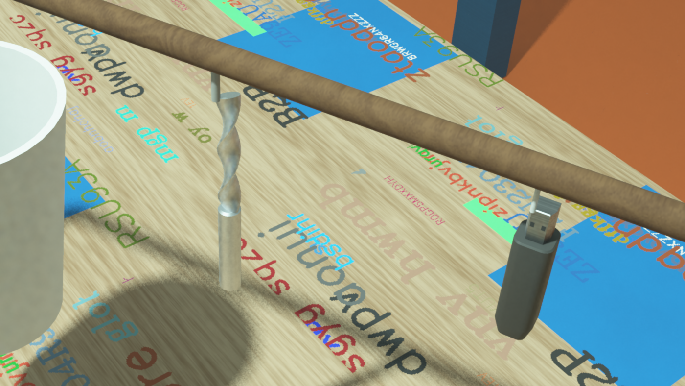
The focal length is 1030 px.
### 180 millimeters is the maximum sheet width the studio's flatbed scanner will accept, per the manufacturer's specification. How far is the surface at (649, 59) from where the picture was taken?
around 2087 millimeters

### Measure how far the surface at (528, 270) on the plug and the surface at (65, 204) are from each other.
around 339 millimeters

